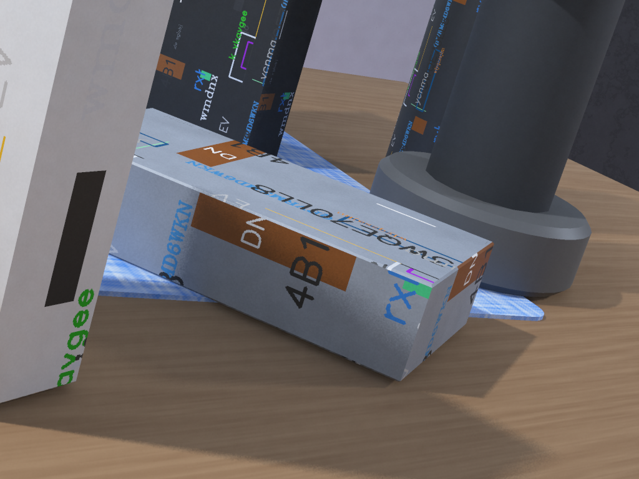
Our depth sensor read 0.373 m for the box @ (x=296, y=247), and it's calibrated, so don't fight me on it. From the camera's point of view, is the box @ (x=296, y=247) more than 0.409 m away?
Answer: no
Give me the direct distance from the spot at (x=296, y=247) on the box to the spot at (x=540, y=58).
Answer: Straight line: 0.154 m.
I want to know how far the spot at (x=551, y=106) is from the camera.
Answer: It's 0.48 m away.
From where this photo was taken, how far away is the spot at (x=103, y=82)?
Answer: The depth is 0.27 m.
